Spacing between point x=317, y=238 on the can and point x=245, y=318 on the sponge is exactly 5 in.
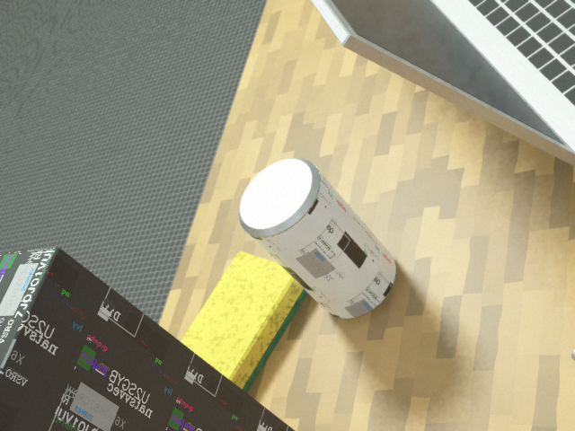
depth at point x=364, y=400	24.8 in
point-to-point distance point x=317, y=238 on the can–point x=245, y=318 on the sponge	5 in
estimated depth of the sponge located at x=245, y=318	27.7 in
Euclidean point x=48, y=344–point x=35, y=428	1.3 in
